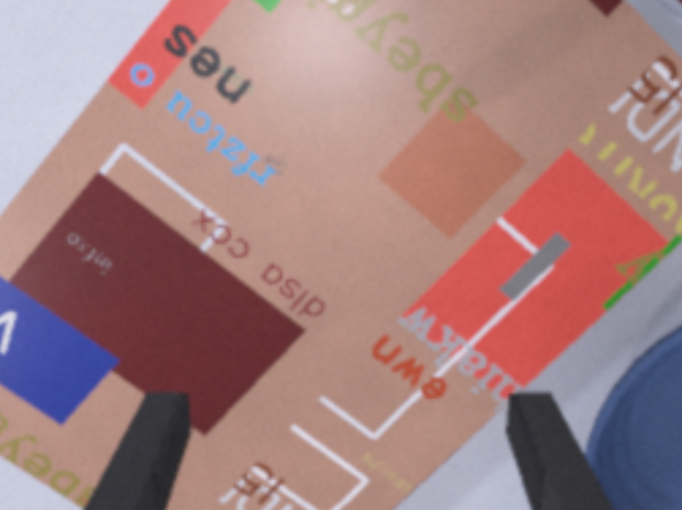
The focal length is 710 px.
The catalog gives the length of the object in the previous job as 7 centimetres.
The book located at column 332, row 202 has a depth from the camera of 22 centimetres.
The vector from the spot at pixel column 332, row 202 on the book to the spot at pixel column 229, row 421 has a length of 9 centimetres.
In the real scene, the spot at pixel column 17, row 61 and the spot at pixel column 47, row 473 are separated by 14 centimetres, point to point.
